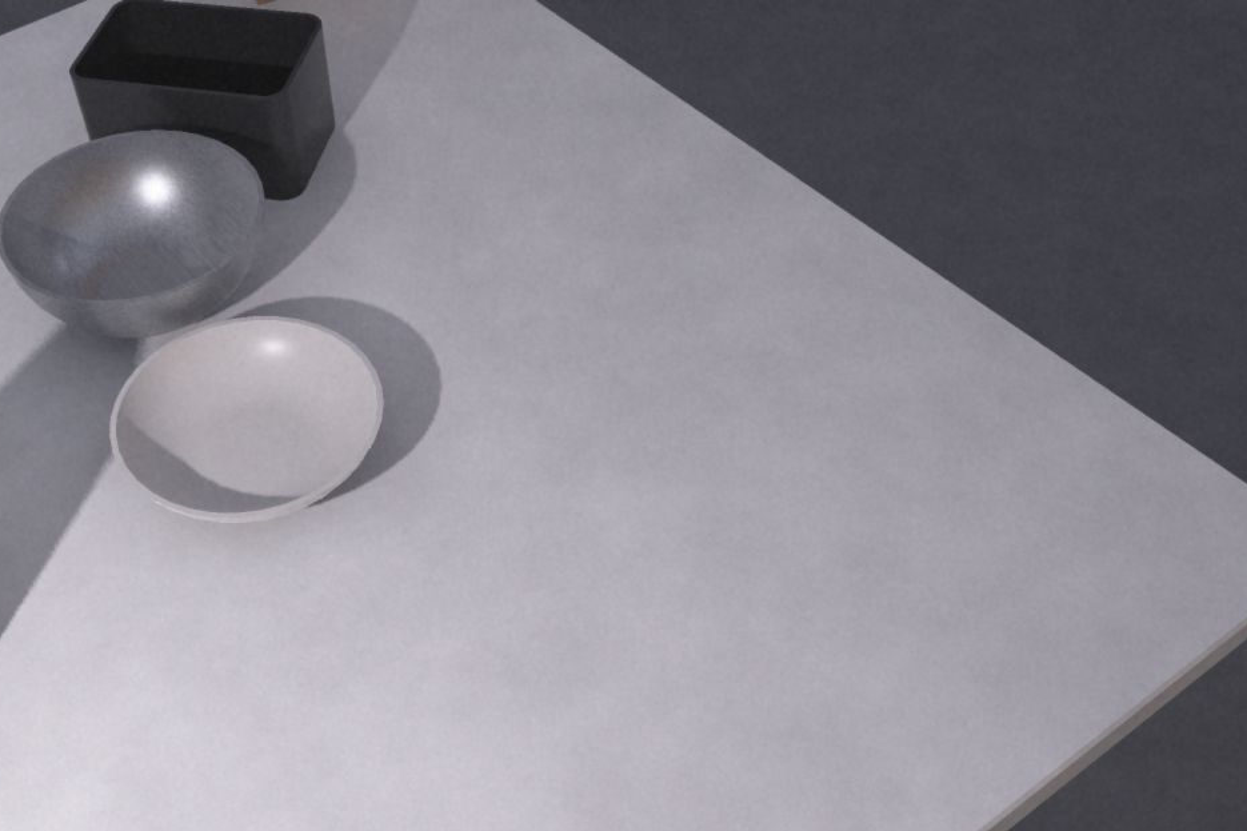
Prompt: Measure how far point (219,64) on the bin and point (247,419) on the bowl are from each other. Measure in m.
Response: 0.28

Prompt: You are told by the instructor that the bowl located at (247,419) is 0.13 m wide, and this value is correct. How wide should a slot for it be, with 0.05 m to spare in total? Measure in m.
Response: 0.18

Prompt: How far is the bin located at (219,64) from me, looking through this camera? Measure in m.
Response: 0.84

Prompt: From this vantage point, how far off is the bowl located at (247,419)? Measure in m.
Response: 0.7

